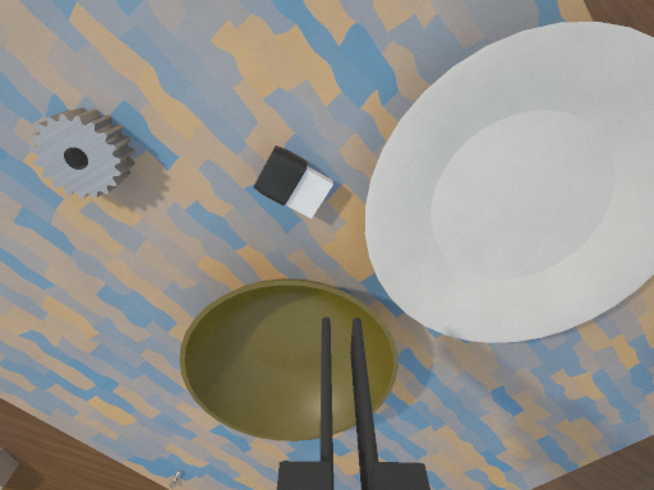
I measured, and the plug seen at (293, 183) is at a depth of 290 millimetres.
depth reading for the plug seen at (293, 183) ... 290 millimetres
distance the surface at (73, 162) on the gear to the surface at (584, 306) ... 417 millimetres
